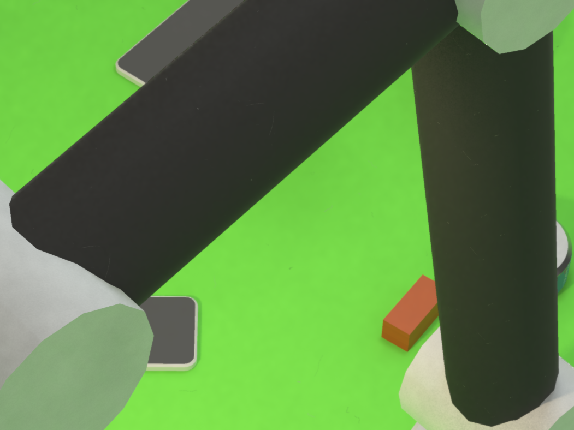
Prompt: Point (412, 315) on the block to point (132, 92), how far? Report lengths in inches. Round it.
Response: About 14 inches.

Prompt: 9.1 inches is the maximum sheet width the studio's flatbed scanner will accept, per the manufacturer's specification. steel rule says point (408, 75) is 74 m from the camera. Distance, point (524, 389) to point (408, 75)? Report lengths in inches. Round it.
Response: About 20 inches.

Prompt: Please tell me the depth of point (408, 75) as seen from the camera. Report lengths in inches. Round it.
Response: I think there's been a mix-up: it looks like 74 inches, not 74 m.

